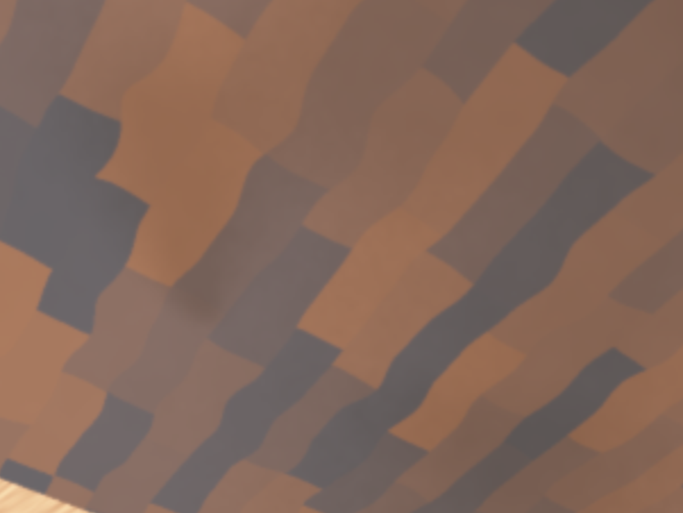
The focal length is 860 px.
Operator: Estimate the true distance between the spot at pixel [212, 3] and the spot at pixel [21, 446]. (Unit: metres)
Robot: Roughly 0.116 m.
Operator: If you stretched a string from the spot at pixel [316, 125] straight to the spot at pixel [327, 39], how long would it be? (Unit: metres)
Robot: Around 0.014 m.
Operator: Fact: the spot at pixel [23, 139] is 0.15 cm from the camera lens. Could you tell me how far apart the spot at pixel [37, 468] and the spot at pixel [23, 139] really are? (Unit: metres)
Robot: ~0.088 m
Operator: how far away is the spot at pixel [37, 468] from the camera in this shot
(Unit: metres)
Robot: Roughly 0.202 m.
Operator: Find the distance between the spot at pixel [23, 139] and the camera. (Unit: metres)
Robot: About 0.148 m, going by the photo. Is 0.15 cm a typo?
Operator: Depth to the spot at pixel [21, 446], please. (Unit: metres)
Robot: Depth: 0.198 m.
